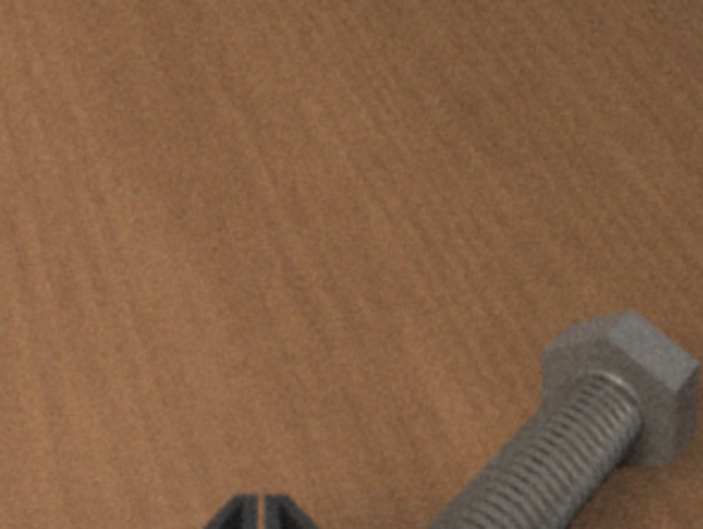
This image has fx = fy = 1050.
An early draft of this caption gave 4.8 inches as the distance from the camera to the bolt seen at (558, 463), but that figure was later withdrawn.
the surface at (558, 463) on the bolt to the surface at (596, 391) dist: 0.8 inches.
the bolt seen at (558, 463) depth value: 6.8 inches.
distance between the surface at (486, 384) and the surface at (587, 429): 1.2 inches.
